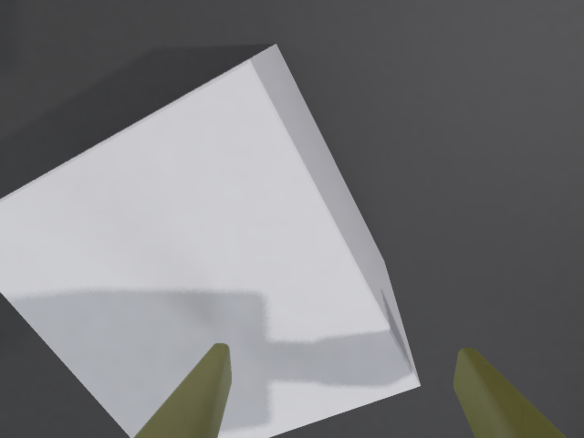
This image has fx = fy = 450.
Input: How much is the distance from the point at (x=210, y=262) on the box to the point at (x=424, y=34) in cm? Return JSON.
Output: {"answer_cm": 14.1}
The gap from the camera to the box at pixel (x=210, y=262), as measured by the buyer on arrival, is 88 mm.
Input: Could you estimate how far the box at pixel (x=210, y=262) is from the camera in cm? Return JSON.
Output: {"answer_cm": 8.8}
